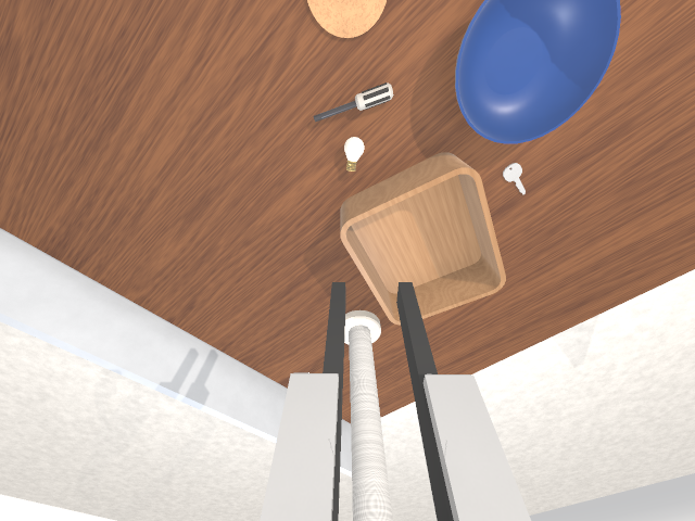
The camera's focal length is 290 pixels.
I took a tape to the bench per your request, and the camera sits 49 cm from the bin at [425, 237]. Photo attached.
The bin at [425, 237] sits 49 cm from the camera.
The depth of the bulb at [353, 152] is 39 cm.
